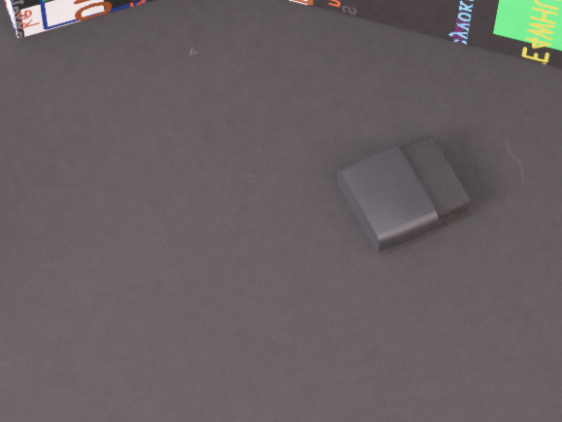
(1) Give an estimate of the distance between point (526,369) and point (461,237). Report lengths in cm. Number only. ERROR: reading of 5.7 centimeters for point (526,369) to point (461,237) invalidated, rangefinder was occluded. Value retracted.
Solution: 4.4
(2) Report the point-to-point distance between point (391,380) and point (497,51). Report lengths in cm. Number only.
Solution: 11.2
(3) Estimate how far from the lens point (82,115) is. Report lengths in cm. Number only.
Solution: 63.8
